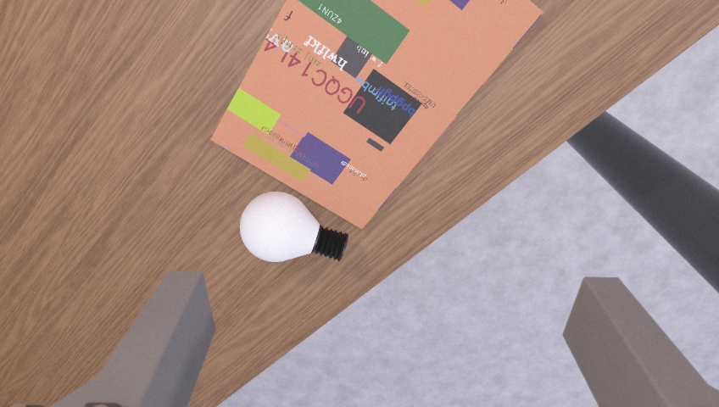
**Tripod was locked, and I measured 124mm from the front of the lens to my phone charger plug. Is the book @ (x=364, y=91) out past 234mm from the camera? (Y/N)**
Y

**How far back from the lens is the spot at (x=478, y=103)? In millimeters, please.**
337mm

